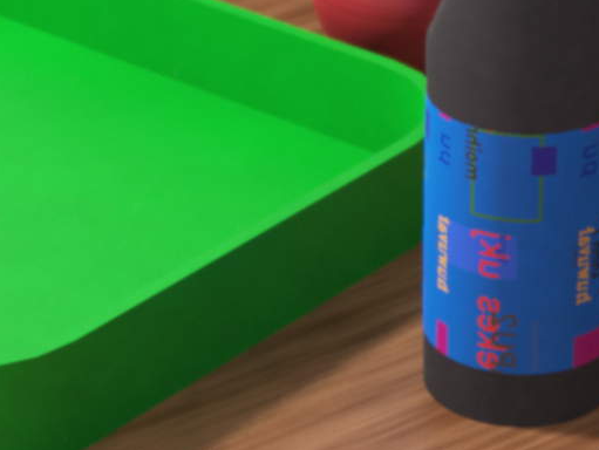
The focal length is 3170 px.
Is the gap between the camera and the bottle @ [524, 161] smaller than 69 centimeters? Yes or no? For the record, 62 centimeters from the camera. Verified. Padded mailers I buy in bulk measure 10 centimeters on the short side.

yes

